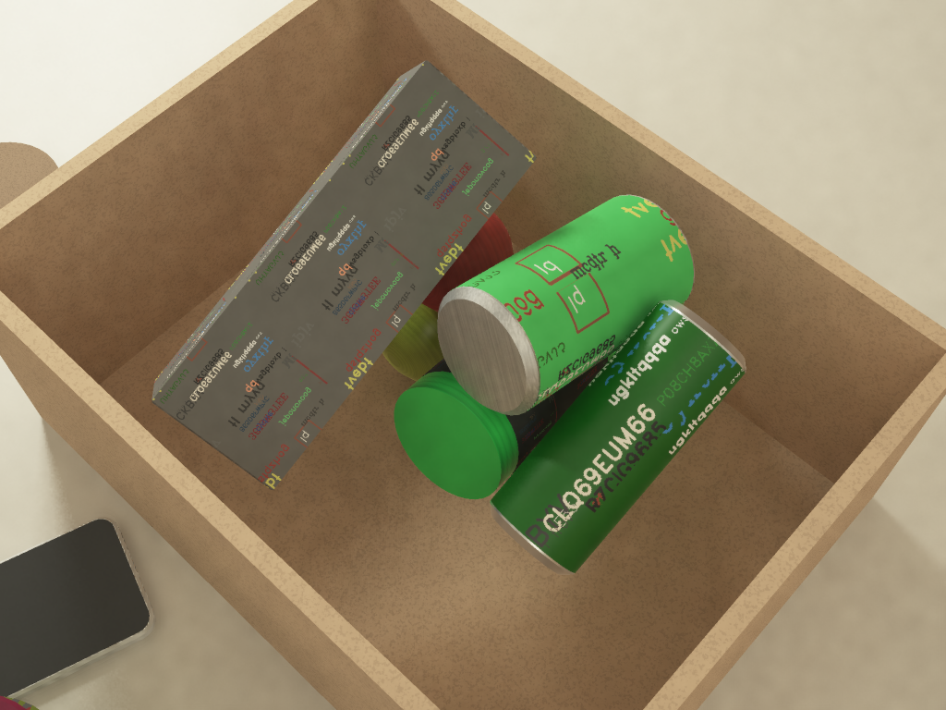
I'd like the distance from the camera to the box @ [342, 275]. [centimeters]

56.9

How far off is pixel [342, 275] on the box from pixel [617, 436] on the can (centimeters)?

14.8

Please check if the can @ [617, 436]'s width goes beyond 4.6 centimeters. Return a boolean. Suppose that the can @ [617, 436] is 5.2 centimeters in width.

True

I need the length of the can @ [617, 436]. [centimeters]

13.3

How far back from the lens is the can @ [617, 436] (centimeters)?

55.6

